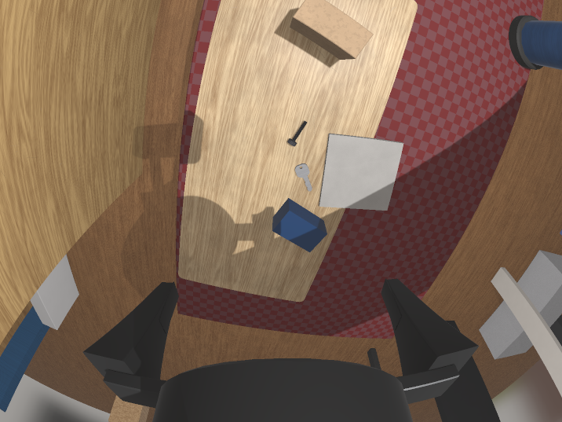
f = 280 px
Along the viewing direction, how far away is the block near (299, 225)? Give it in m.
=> 0.381 m
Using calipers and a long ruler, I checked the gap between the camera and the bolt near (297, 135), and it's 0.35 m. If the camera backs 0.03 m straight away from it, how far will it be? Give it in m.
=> 0.38 m
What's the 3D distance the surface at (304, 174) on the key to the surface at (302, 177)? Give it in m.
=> 0.008 m
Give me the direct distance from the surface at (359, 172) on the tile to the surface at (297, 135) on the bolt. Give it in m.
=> 0.104 m
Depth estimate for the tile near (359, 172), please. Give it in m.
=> 0.378 m
